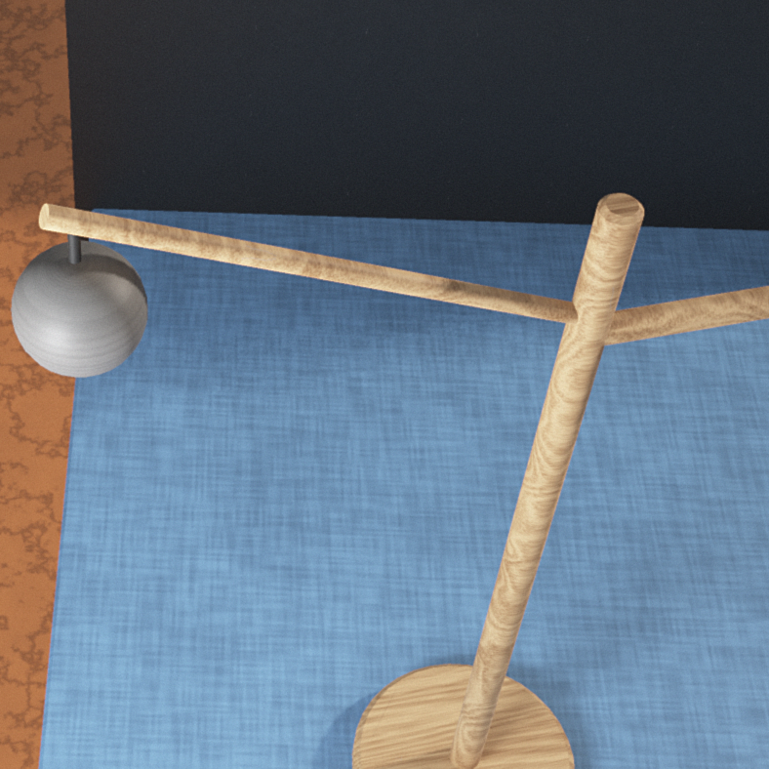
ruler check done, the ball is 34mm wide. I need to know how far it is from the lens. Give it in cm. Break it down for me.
Real size = 3.4 cm (your figure)
Opposite edges: (12, 308), (146, 308)
Size in the image = 146 - 12 = 134 px
Focal length: about 1700 px
Depth = focal length * real size / size in the image = 1700 * 3.4 / 134 = 43.1 cm
